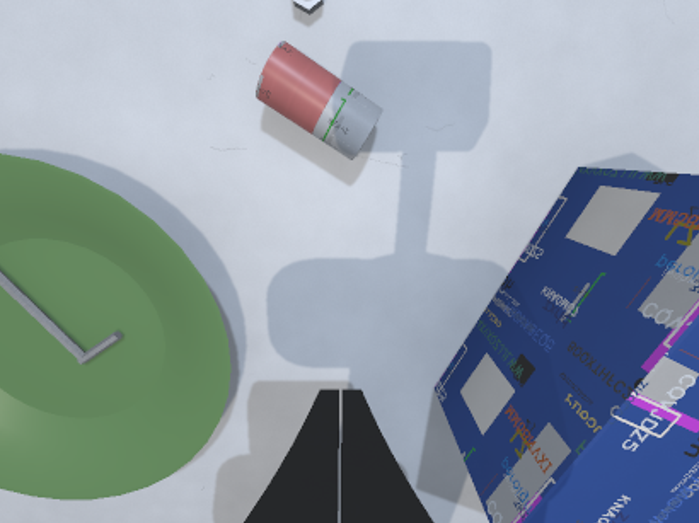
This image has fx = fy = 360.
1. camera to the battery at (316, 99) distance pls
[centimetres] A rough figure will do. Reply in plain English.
Roughly 15 centimetres.
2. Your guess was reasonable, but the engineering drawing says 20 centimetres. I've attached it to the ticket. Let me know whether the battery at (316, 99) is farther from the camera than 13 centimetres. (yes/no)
yes
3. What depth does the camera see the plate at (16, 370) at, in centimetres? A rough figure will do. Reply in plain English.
28 centimetres.
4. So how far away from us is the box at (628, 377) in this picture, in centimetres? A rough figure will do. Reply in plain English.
Depth: 16 centimetres.
